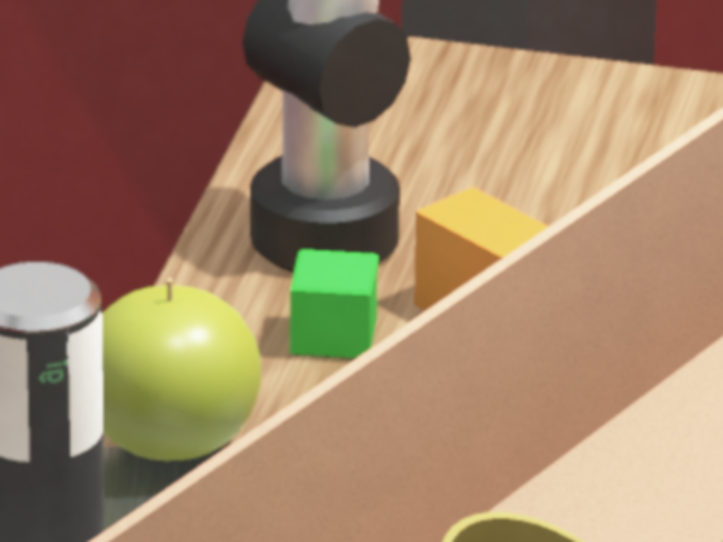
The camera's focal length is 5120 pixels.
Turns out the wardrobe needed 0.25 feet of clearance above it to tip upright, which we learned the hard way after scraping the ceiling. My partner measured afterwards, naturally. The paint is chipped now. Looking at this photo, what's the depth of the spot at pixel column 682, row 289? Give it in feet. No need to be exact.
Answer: 8 feet.
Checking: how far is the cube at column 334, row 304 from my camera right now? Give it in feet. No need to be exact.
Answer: 8 feet.
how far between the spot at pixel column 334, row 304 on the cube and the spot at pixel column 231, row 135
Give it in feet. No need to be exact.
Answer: 6 feet.
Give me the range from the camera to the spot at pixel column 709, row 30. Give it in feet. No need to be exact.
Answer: 14 feet.
